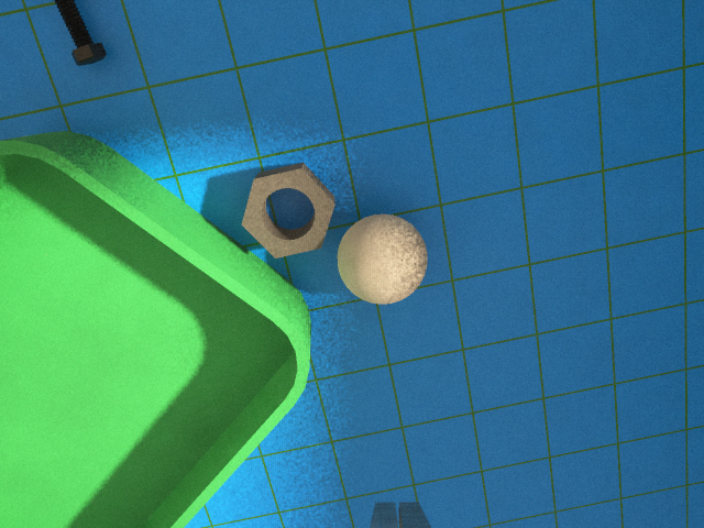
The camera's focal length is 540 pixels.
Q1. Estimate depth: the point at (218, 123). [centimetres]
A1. 25.6

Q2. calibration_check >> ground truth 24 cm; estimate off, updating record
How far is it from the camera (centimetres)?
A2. 24

